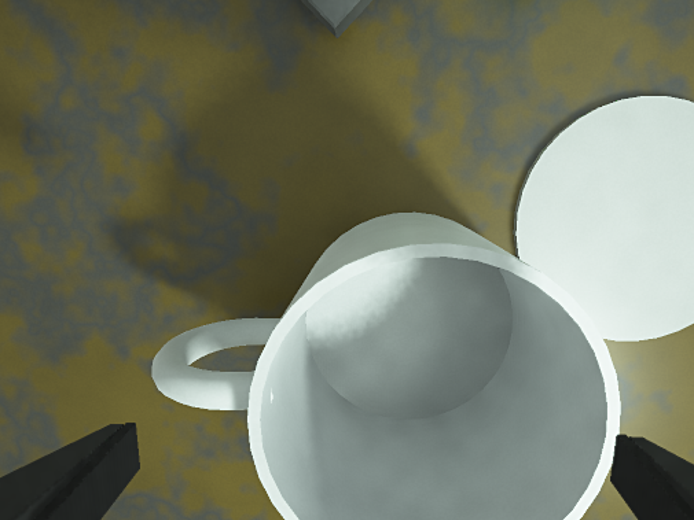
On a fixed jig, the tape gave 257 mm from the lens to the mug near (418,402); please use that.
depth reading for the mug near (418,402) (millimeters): 257
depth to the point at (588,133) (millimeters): 231
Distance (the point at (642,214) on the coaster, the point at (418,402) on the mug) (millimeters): 140
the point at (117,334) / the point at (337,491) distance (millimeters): 146
